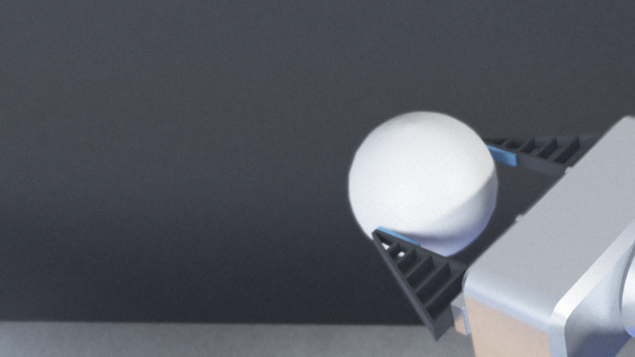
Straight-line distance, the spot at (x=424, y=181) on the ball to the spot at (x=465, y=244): 1.6 inches.
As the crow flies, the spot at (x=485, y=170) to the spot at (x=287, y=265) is 30 inches.
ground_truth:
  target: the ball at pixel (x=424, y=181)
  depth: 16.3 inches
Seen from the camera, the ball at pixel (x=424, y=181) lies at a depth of 16.3 inches.
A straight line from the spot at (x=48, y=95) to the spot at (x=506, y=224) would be 19.8 inches long.
